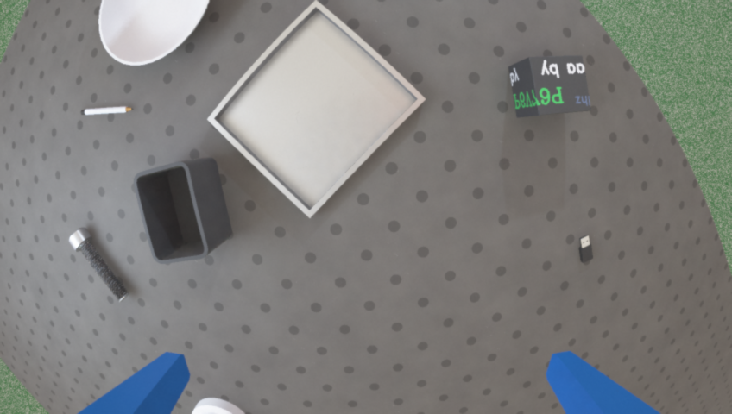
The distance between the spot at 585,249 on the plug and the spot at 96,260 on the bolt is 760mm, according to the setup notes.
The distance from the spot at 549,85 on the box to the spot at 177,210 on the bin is 508mm.
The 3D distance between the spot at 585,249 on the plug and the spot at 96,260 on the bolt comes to 760mm.
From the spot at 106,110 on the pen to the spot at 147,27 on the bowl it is 138mm.
